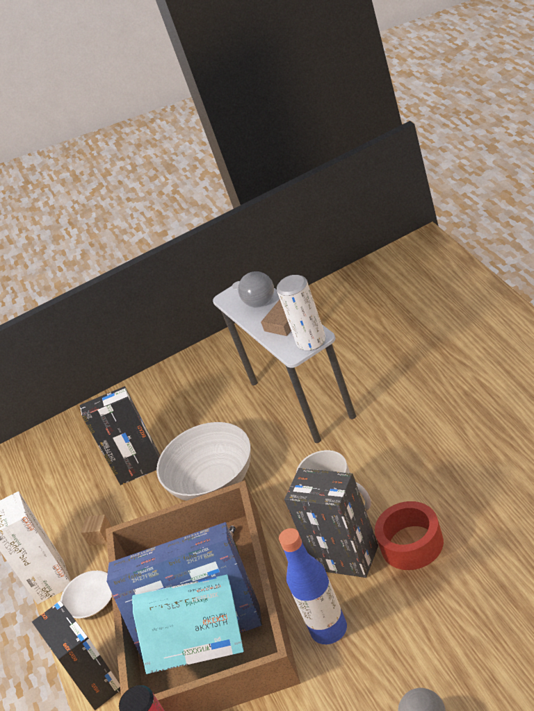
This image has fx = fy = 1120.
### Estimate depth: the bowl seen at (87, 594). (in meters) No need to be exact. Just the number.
2

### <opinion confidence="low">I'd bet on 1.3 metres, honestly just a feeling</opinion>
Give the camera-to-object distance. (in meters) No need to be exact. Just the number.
2

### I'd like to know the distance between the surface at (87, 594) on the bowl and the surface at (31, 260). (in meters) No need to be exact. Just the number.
2.4

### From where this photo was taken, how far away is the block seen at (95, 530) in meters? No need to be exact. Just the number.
2

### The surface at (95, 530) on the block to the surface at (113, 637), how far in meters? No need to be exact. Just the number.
0.2

